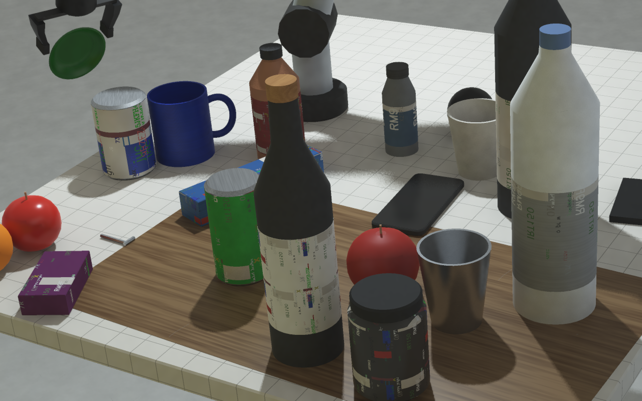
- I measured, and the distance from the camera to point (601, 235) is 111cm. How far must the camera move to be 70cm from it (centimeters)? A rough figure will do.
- 41cm
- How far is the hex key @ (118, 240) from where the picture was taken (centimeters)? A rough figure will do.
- about 117cm
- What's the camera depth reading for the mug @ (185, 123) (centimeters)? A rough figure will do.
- about 128cm
